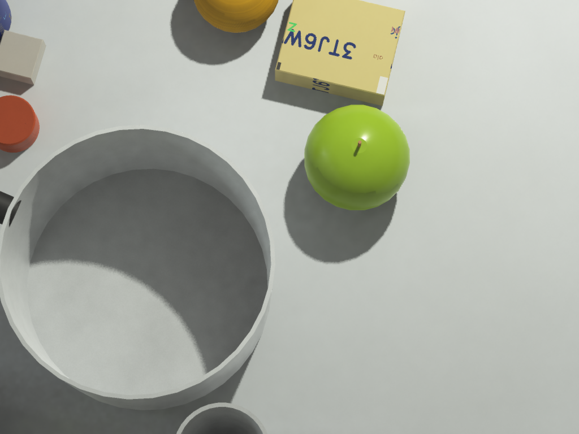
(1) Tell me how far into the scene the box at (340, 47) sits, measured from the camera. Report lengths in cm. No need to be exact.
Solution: 131
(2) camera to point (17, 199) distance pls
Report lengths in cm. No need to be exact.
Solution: 120
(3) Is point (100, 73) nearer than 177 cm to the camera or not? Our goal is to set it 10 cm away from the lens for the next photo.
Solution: Yes
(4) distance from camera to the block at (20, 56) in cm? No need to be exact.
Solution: 132
